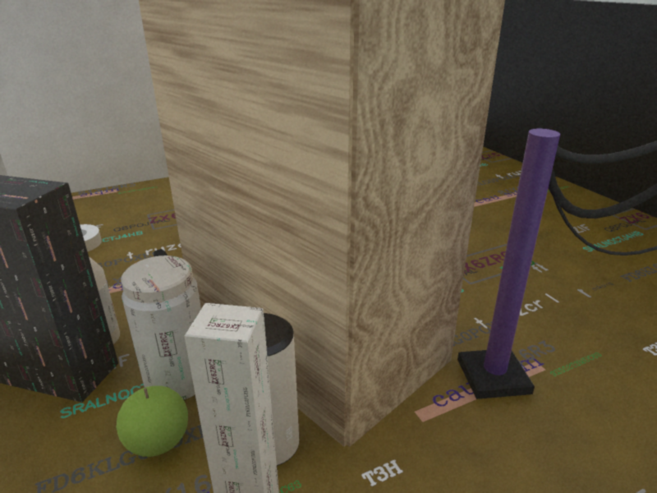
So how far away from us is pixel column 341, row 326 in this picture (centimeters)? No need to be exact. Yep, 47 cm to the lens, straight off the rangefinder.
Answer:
The depth of pixel column 341, row 326 is 47 cm.
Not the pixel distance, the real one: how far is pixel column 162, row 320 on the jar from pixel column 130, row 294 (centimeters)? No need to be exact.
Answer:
A string stretched from pixel column 162, row 320 on the jar to pixel column 130, row 294 would measure 4 cm.
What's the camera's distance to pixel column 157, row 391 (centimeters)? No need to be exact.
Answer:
The range from the camera to pixel column 157, row 391 is 53 cm.
